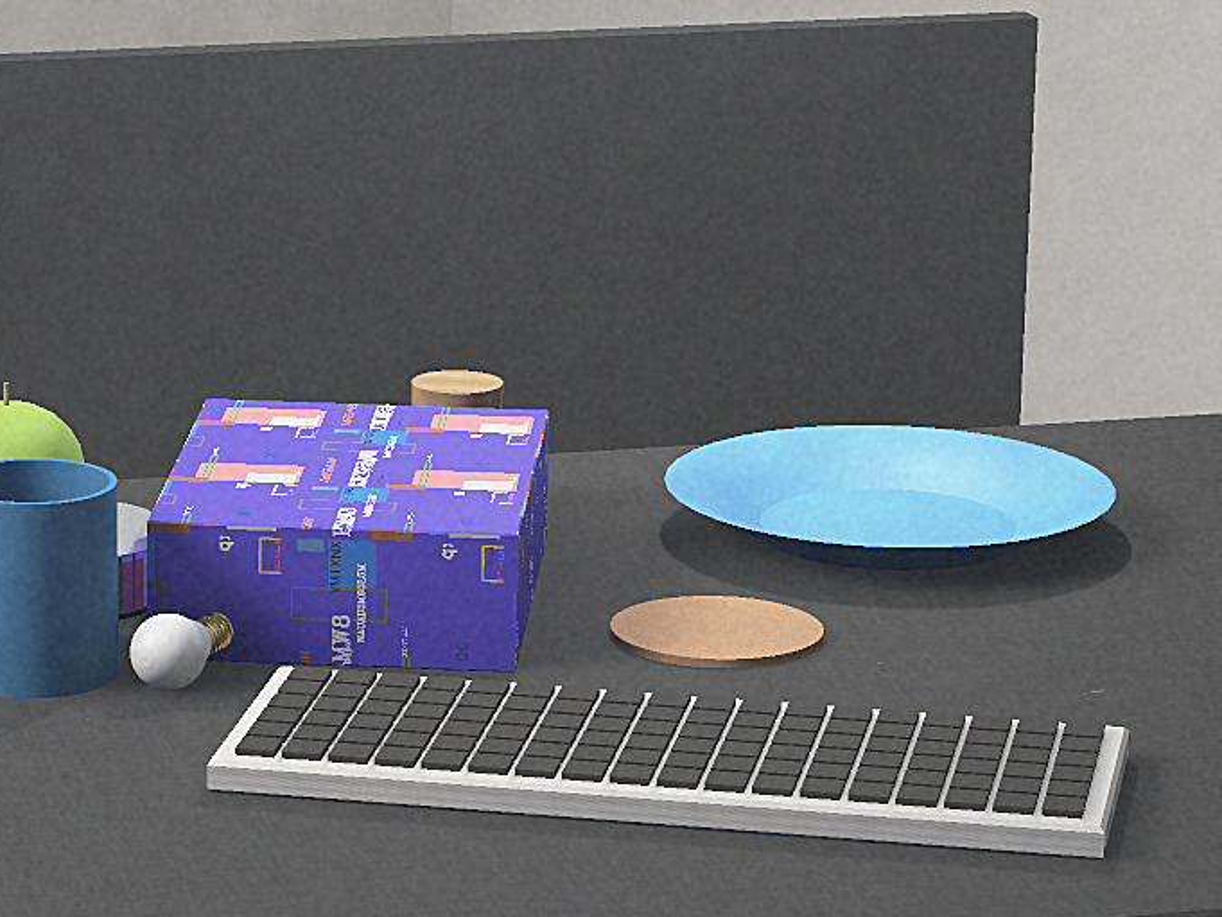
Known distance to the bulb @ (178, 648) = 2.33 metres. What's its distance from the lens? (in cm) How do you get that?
Depth = 233.0 cm, as given
There's nothing to calculate: the depth is 233.0 cm.
